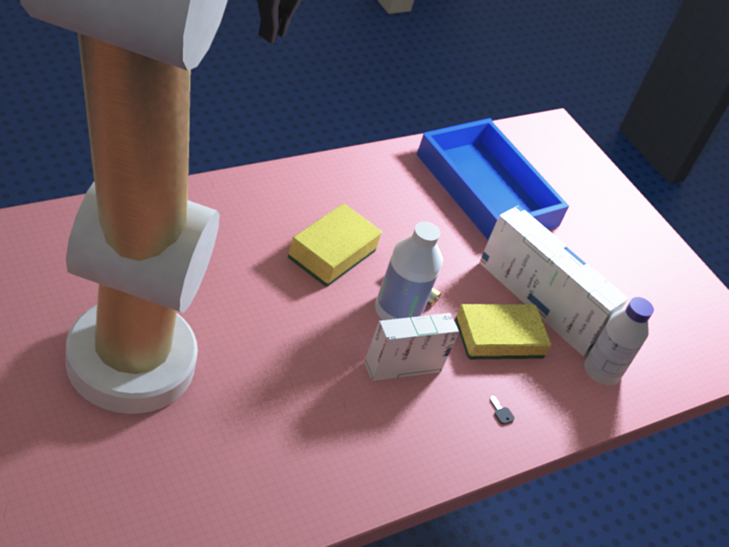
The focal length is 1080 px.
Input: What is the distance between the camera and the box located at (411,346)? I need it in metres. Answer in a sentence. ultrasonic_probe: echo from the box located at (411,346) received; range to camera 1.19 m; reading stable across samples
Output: Relative to the camera, the box located at (411,346) sits at a depth of 1.19 m.
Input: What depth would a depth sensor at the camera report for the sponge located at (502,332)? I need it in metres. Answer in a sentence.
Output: The sponge located at (502,332) is at a depth of 1.28 m.
